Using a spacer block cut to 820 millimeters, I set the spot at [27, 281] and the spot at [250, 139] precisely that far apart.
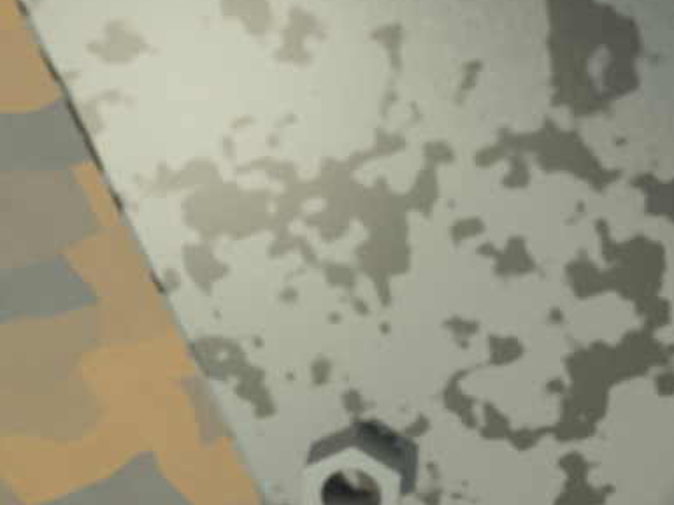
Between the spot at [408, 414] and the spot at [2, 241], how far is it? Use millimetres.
I get 813 millimeters.
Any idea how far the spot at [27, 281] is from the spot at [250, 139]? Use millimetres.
Straight line: 820 millimeters.
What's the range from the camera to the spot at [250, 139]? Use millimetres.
139 millimeters from the camera.
